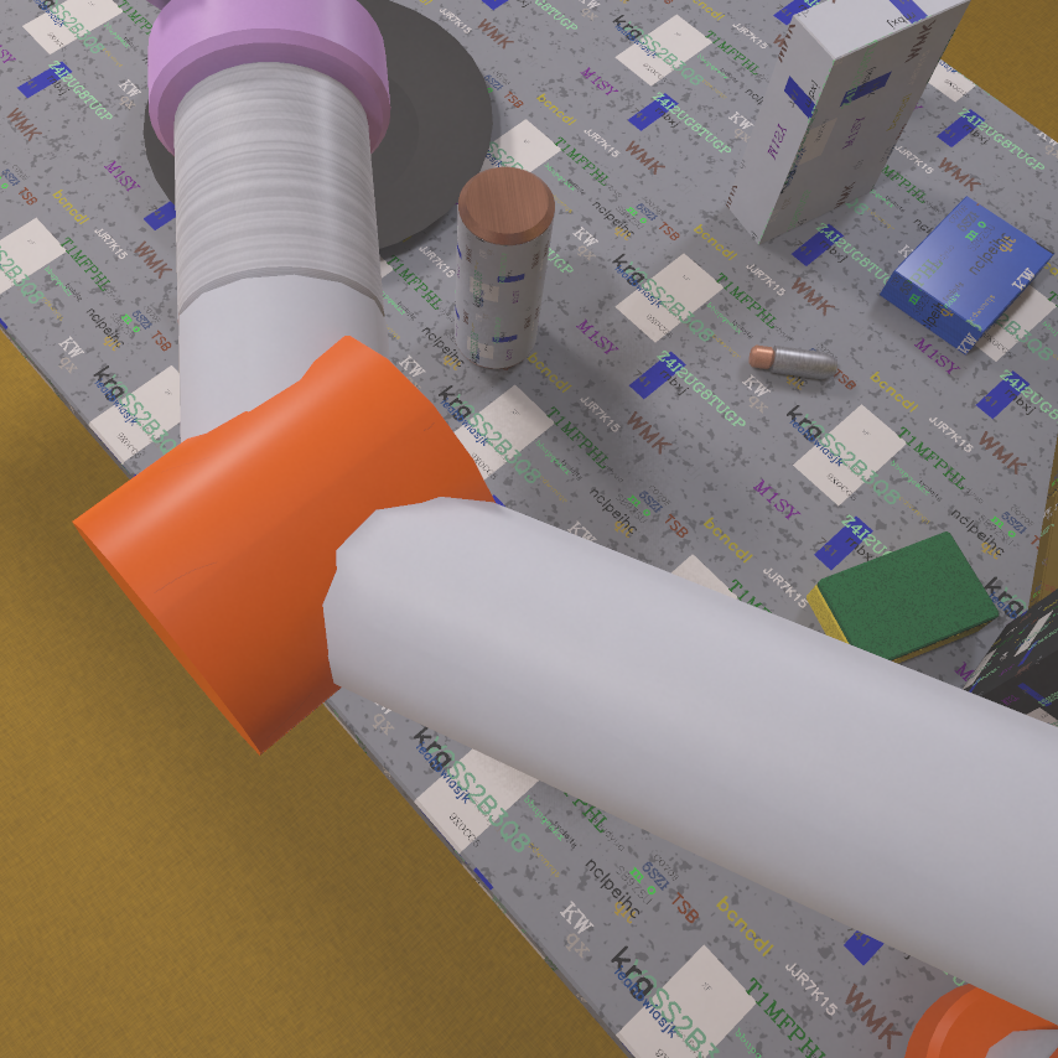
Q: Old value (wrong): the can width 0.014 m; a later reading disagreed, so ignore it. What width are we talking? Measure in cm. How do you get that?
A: Depth ~ 64.5 cm
Endpoints: (456, 266), (545, 269)
Span in the image = sqrt((545 - 456)**2 + (269 - 266)**2) = 89 px
Focal length ~ 1140 px
Physical span = depth * span in the image / focal length = 64.5 * 89 / 1140 = 5.0 cm
